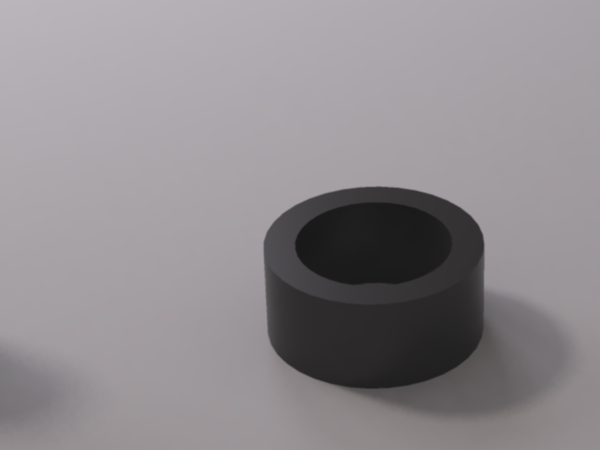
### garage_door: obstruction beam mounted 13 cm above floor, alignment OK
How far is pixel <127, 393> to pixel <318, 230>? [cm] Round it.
13 cm.

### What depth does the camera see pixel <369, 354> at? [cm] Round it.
106 cm.

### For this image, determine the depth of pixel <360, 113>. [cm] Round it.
129 cm.

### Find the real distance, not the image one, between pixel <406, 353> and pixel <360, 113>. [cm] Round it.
27 cm.

